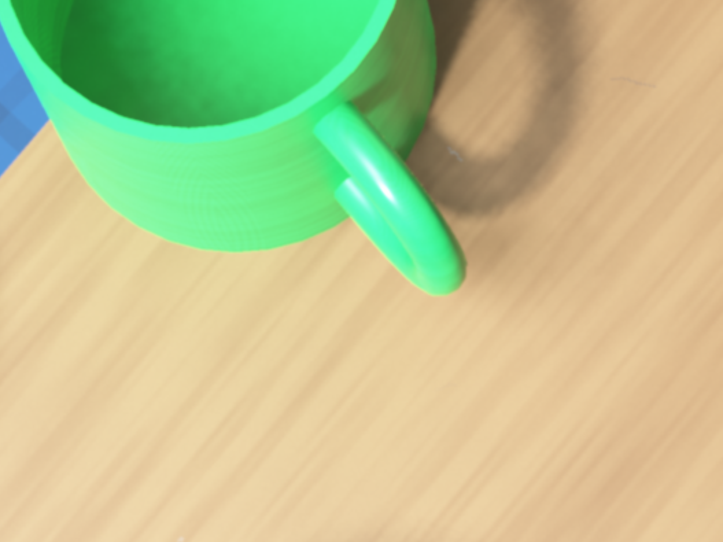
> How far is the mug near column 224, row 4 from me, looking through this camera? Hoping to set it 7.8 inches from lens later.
around 38.5 inches
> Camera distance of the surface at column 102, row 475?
around 37.7 inches
